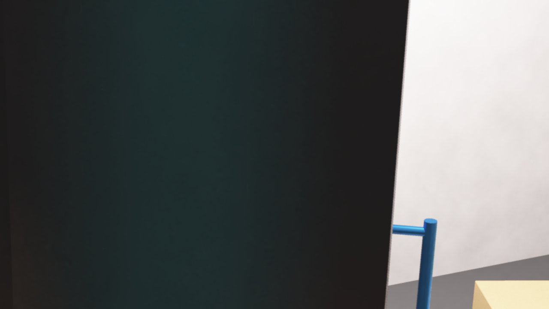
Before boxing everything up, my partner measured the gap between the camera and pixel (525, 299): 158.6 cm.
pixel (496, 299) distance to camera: 158.3 cm
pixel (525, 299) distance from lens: 158.6 cm
